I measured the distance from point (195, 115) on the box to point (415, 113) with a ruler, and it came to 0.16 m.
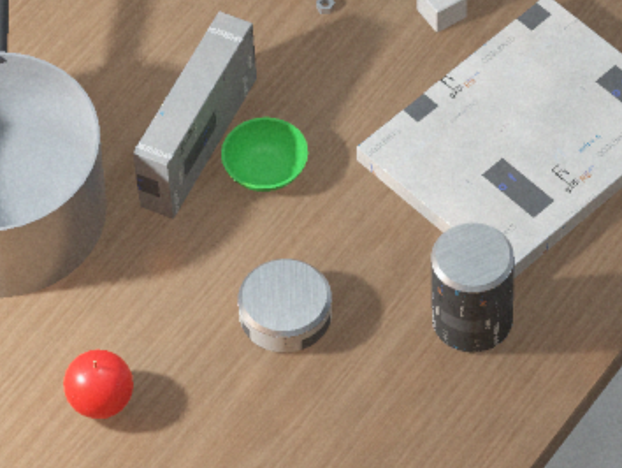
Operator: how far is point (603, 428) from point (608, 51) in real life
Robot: 0.69 m.
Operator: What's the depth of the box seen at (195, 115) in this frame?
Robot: 2.37 m.
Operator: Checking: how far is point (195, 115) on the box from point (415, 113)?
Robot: 0.16 m.
